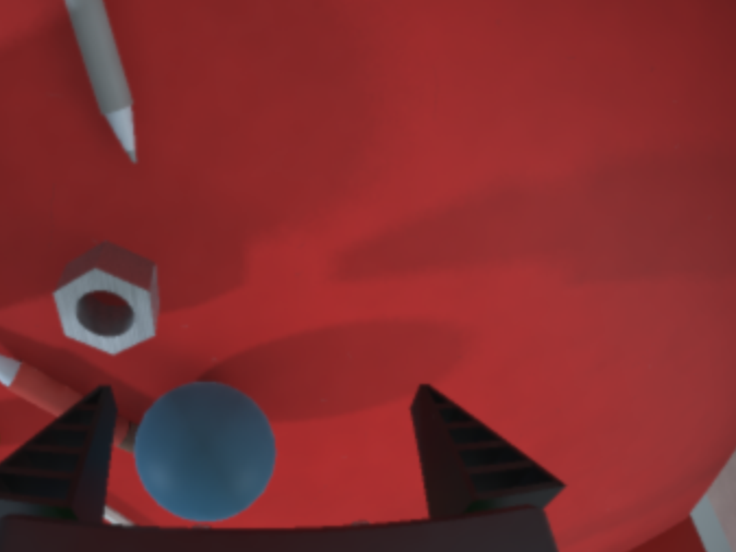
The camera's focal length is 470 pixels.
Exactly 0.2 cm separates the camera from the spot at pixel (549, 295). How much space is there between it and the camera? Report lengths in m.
0.2 cm can't be right. It looks like about 0.201m.
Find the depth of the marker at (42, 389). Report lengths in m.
0.152m from the camera.
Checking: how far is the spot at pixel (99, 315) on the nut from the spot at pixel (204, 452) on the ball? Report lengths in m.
0.061m or so.
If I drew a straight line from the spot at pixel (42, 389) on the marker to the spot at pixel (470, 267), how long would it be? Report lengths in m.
It's about 0.178m.
